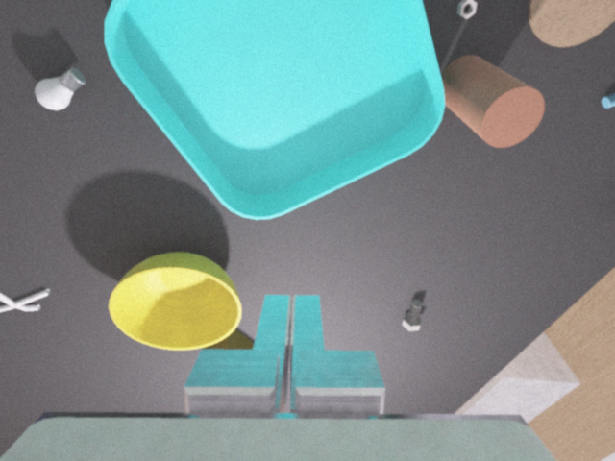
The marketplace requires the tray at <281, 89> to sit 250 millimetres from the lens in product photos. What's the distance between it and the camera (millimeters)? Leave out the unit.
342
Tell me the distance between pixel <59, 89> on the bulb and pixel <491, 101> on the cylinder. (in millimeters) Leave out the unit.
342
